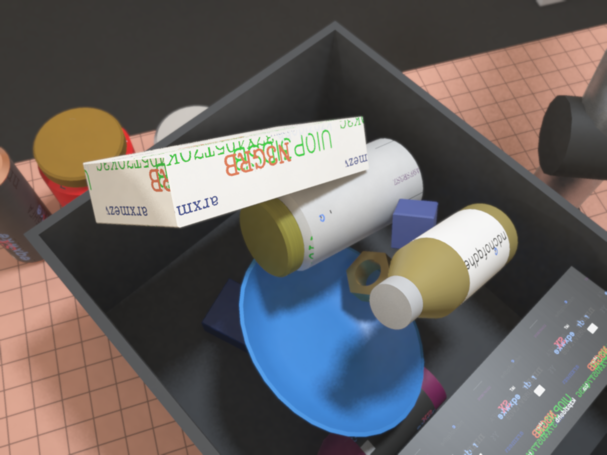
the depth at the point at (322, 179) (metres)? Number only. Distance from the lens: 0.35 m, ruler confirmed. 0.35
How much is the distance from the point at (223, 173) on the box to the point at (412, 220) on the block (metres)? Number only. 0.139
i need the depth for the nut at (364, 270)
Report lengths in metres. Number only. 0.44
